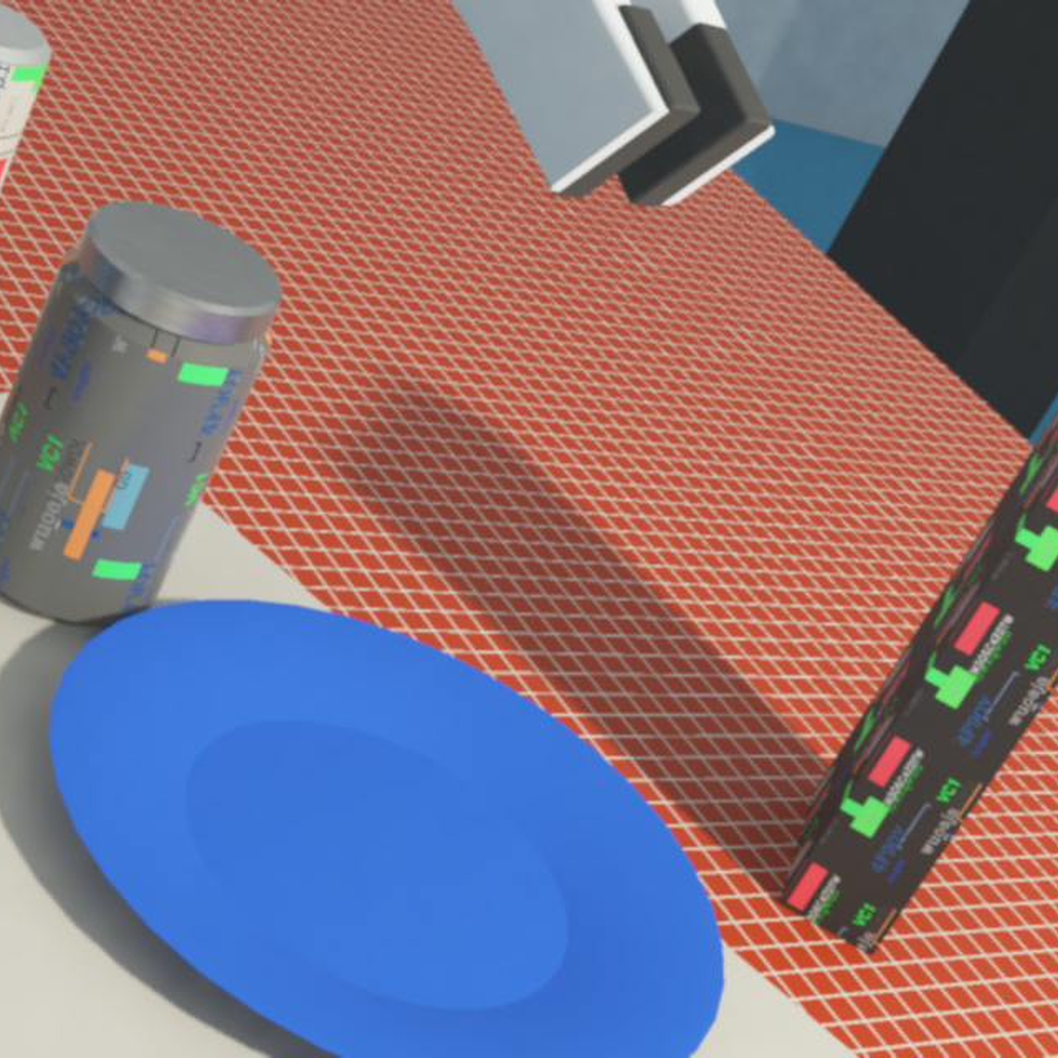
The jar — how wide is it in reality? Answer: 7.4cm.
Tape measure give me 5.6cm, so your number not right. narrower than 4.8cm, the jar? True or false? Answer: False.
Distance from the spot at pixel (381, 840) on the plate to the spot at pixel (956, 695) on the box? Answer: 15.7cm.
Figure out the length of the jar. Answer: 11.3cm.
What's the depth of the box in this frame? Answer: 66cm.
